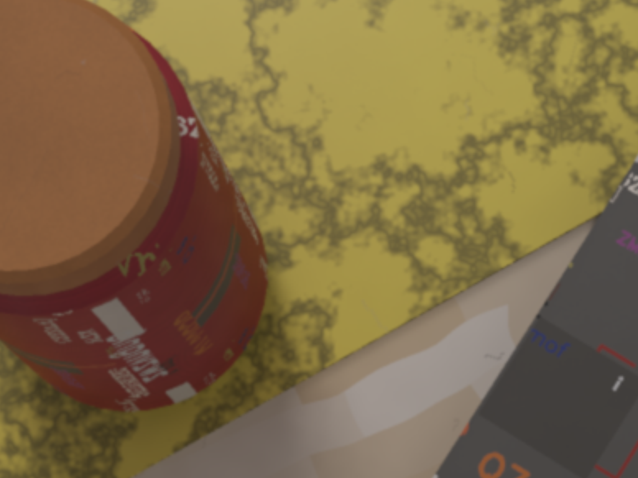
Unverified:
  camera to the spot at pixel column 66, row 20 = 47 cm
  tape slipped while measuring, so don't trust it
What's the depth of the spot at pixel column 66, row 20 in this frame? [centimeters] about 55 cm
